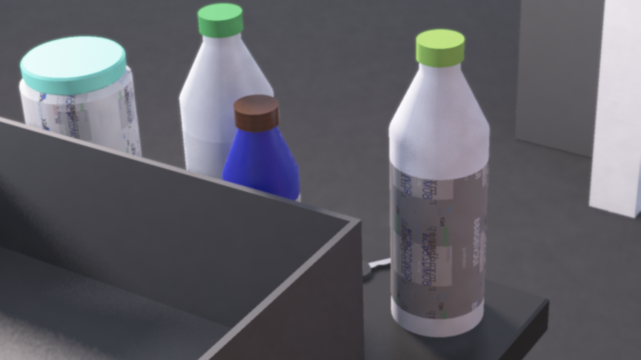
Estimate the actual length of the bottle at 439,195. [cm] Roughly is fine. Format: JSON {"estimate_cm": 21}
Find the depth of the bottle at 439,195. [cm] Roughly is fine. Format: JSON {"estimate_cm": 83}
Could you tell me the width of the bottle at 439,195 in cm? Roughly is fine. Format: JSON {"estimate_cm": 6}
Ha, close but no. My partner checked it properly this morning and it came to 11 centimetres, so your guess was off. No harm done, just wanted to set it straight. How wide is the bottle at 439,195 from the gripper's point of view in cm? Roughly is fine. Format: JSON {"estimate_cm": 11}
